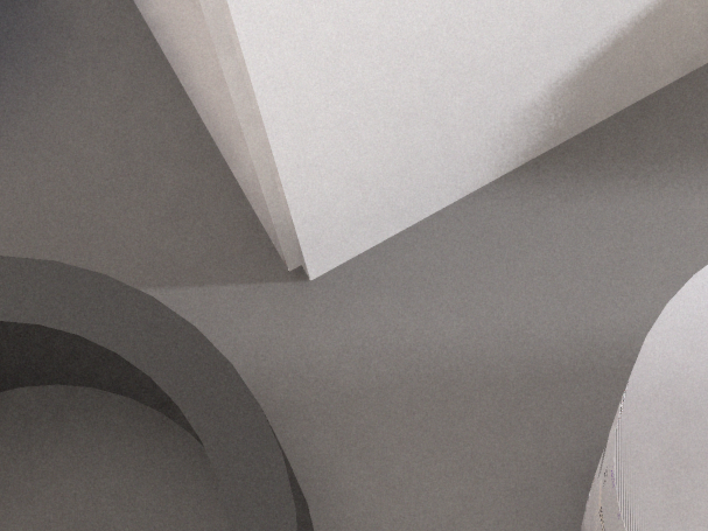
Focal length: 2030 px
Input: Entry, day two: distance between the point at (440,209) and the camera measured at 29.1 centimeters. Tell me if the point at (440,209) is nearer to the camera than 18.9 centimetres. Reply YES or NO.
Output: NO.
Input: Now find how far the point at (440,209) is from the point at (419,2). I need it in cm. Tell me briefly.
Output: Straight line: 7.7 centimetres.
